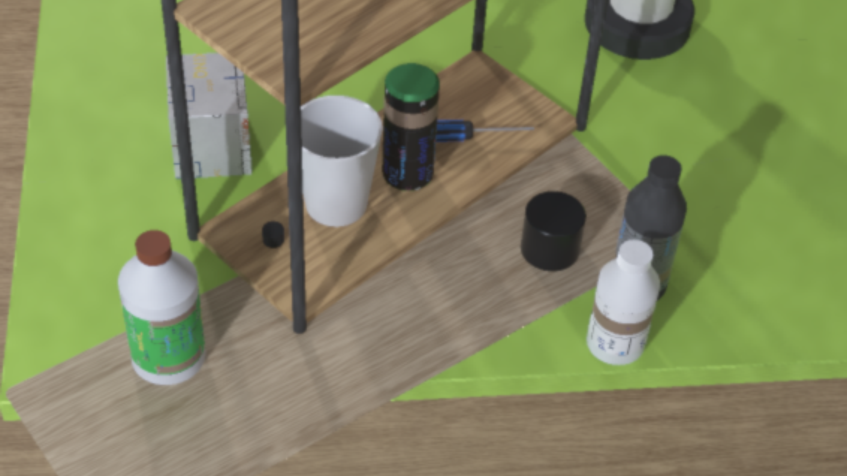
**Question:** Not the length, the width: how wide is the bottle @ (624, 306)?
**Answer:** Something like 0.05 m.

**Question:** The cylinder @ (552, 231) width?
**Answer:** 0.06 m, roughly.

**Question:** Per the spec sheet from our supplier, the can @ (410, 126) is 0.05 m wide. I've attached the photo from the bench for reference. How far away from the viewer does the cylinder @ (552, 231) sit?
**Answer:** That's 1.46 m.

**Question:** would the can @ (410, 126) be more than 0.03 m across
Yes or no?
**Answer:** Yes.

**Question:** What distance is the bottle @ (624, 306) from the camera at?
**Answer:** The camera is 1.36 m from the bottle @ (624, 306).

